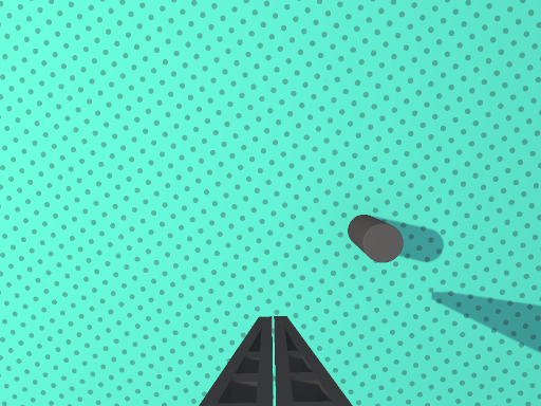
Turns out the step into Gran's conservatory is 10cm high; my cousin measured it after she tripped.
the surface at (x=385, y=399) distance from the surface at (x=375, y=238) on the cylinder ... 12cm
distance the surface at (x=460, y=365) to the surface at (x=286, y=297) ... 11.6cm
